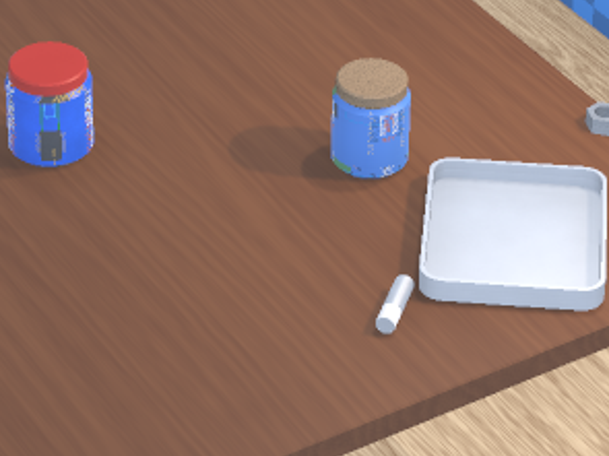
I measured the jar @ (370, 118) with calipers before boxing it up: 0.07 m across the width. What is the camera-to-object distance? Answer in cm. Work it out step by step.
Real size ≈ 7.0 cm (your figure)
Endpoints: (334, 117), (408, 120)
Size in the image = √((408 − 334)² + (120 − 117)²) = 74 px
Focal length ≈ 2810 px
Depth = focal length × real size / size in the image = 2810 × 7.0 / 74 = 265.8 cm
